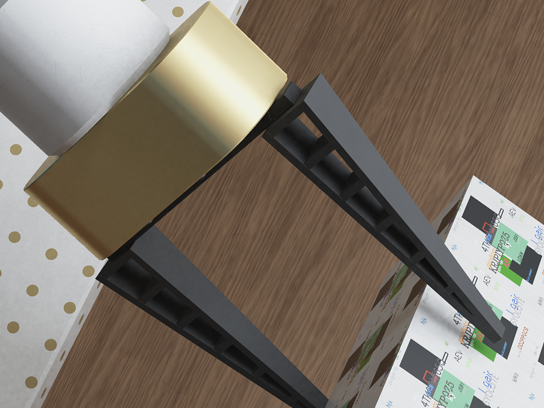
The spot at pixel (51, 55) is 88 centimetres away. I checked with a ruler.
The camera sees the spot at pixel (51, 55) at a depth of 88 centimetres.
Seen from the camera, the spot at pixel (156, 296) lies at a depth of 99.7 centimetres.
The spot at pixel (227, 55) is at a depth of 88.7 centimetres.
